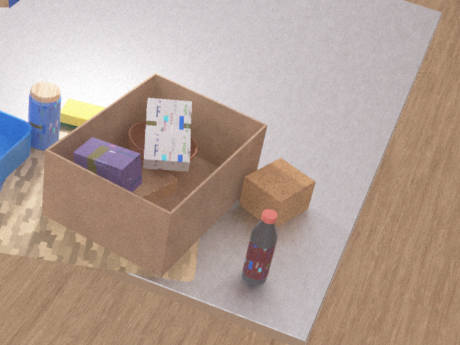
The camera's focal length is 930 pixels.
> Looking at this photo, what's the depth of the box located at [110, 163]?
1.85 m
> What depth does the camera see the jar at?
2.07 m
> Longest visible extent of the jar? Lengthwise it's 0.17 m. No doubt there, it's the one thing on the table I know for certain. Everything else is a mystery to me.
0.17 m
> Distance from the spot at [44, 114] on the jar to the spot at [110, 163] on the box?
0.33 m
